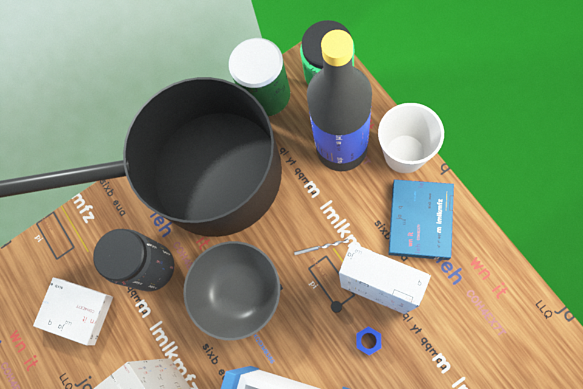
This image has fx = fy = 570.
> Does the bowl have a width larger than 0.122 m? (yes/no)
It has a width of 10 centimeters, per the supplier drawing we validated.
no
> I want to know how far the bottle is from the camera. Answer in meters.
0.489
